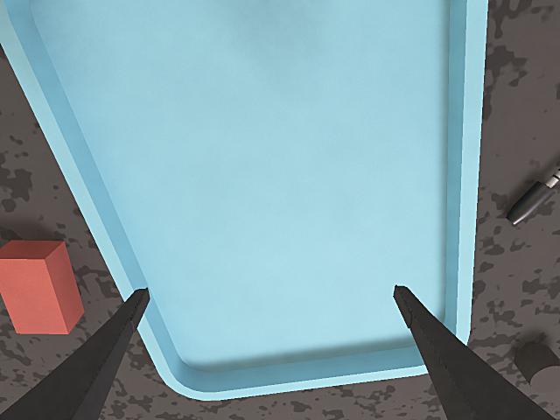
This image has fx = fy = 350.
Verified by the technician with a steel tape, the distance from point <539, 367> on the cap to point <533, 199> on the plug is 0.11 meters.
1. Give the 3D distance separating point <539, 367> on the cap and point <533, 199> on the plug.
0.11 meters.
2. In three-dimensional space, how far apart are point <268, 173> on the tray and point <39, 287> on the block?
0.132 meters.
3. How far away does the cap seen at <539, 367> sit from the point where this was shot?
0.209 meters.
